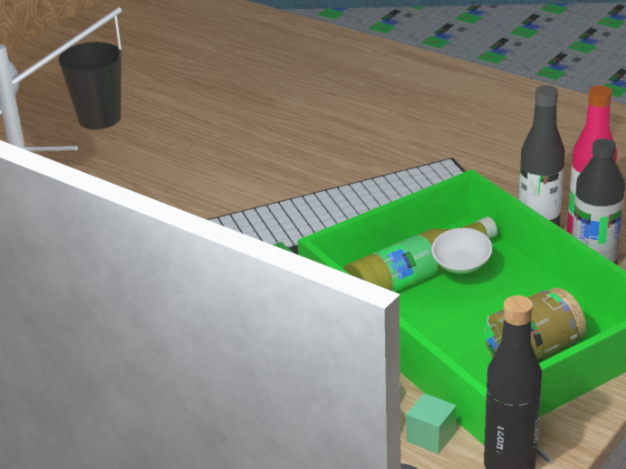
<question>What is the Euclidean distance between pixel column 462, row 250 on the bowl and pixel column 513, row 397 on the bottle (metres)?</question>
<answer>~0.4 m</answer>
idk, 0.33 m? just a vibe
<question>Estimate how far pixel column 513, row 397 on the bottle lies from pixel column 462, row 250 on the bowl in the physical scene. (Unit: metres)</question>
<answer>~0.4 m</answer>
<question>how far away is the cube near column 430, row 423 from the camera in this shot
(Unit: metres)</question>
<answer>~1.58 m</answer>
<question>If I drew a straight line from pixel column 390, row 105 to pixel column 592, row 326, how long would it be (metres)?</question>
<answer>~0.66 m</answer>
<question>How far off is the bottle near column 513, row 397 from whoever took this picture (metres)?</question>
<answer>~1.48 m</answer>
